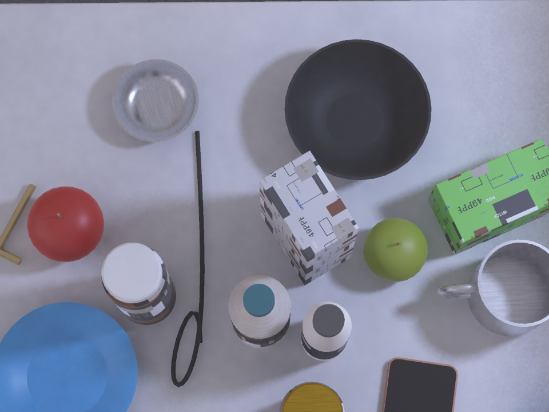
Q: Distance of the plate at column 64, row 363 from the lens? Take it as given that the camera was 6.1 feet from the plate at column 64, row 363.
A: 6.1 feet.
